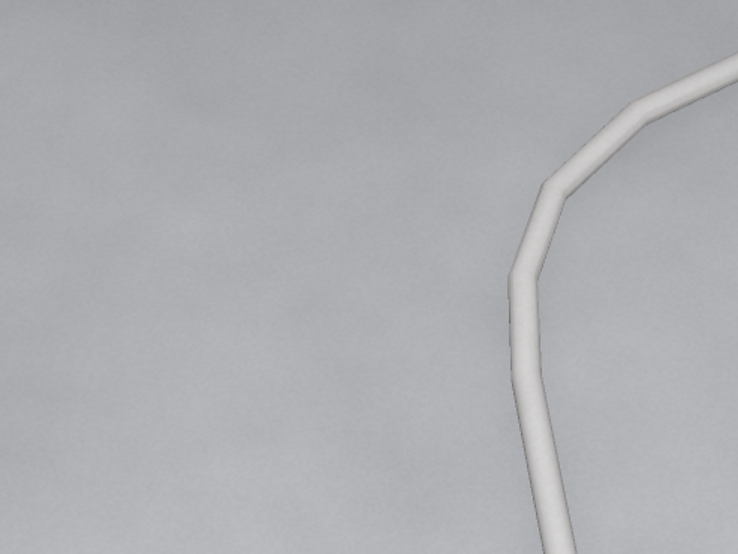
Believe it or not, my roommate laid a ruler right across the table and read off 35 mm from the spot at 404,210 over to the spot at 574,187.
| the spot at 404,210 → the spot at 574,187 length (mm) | 35 |
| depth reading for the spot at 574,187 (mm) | 430 |
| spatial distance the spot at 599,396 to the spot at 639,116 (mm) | 69 |
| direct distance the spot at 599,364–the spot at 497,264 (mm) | 32 |
